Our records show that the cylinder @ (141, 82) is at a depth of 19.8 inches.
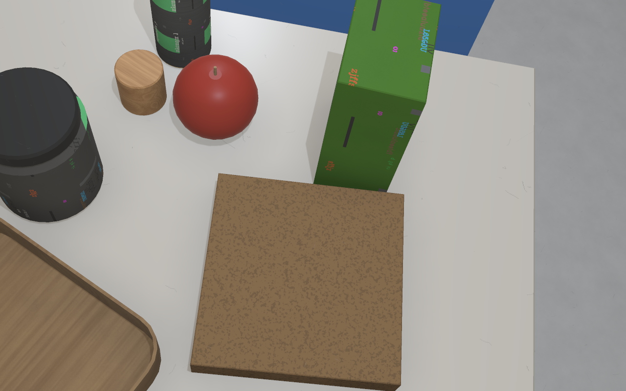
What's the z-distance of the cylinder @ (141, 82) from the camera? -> 19.8 inches
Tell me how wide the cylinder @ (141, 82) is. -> 1.3 inches
